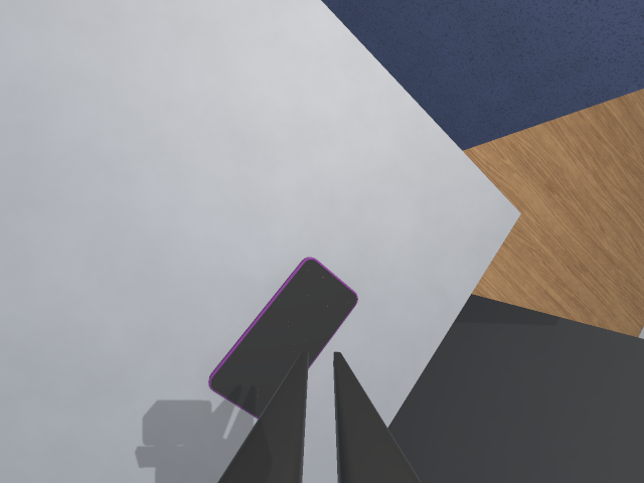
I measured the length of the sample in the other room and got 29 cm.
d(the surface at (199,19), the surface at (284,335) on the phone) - 31.2 cm
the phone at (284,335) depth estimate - 30.6 cm
